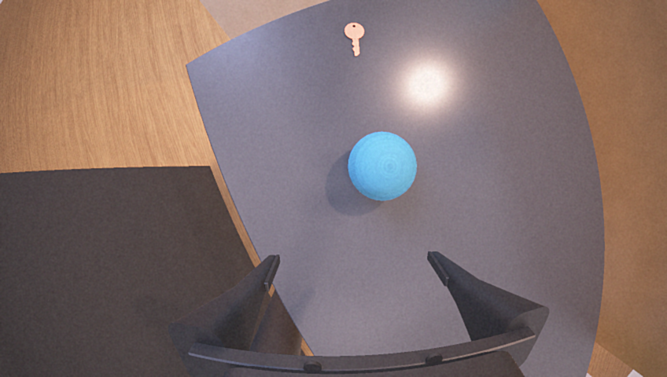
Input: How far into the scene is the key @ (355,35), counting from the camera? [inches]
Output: roughly 10.6in
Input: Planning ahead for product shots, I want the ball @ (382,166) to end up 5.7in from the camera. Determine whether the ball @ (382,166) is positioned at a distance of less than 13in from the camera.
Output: yes
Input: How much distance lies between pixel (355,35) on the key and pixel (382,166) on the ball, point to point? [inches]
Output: roughly 6.6in
